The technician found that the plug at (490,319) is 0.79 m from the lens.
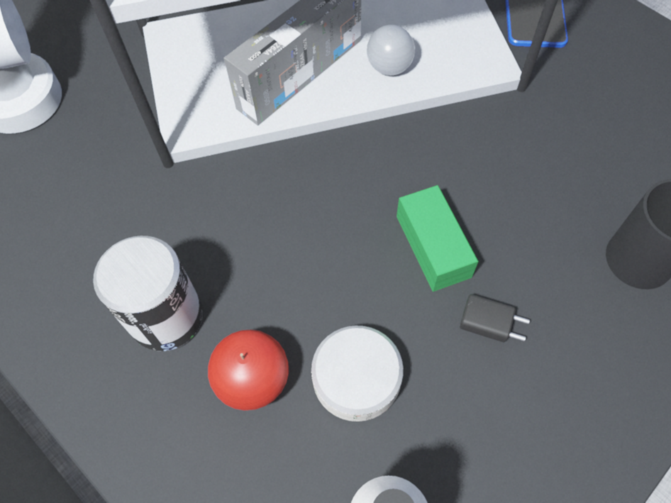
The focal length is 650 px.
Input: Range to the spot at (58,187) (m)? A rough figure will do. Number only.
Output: 0.92
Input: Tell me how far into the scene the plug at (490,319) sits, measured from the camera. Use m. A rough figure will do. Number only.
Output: 0.79
